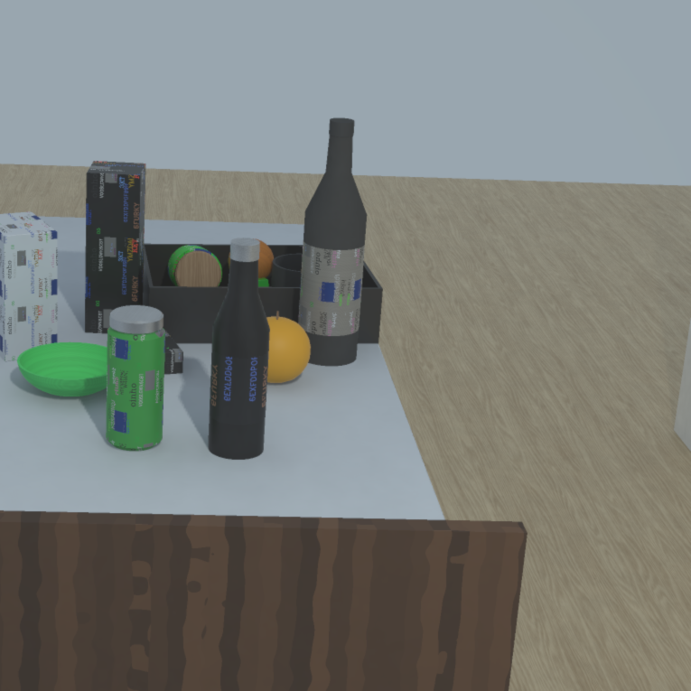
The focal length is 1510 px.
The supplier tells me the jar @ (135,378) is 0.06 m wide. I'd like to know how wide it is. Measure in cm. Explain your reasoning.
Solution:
Real span = 6.0 cm (given)
So the width is 6.0 cm.
